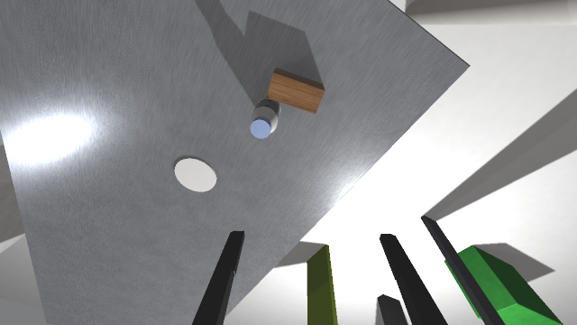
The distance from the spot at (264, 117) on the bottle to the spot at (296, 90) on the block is 7 cm.
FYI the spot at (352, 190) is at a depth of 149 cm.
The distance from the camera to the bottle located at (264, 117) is 31 cm.
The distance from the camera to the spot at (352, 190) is 149 cm.
